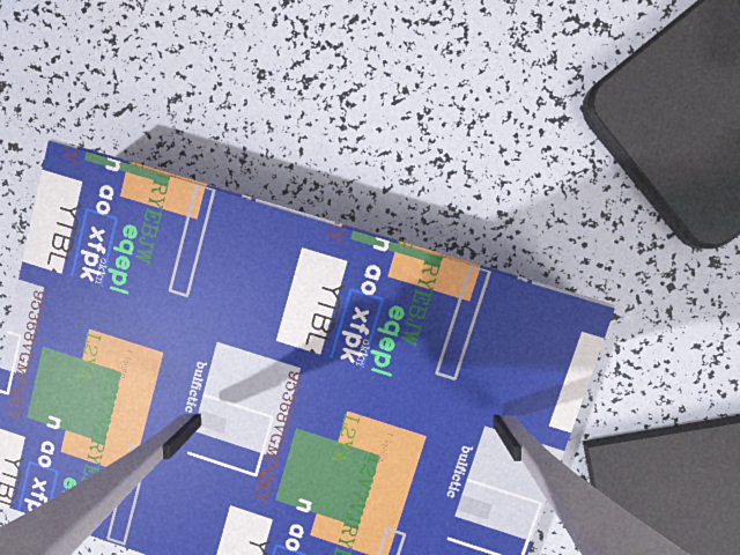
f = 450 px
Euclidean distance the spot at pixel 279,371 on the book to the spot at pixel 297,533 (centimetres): 5.9
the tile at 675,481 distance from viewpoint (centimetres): 17.7
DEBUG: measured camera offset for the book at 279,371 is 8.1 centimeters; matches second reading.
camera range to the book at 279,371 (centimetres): 8.1
